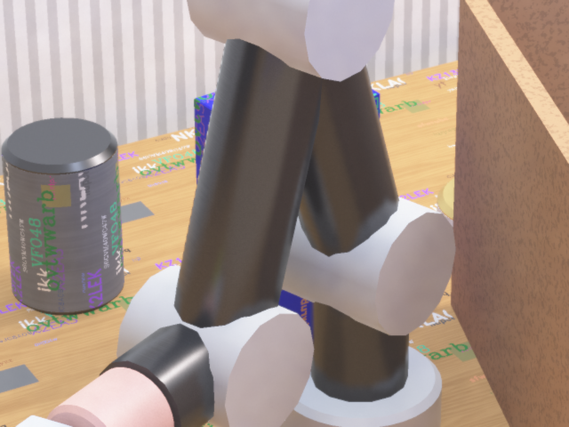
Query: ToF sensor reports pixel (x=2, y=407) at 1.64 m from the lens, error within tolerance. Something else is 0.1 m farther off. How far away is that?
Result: 1.74 m
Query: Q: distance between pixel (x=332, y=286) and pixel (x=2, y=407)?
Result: 0.28 m
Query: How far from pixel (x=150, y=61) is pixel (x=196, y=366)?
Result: 0.63 m
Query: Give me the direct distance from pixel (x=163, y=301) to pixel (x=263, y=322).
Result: 0.07 m
